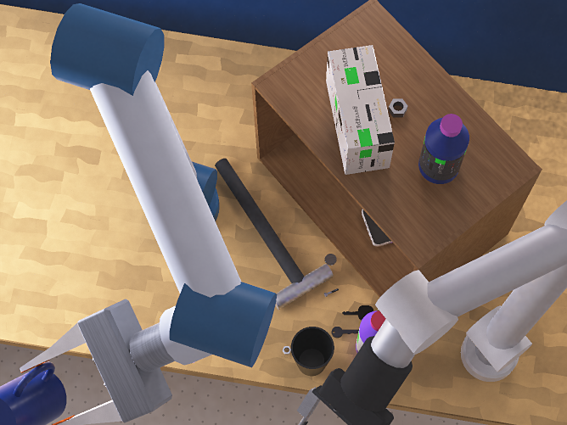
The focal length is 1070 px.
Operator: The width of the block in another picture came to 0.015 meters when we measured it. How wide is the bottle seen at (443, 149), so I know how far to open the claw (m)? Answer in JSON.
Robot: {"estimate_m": 0.06}
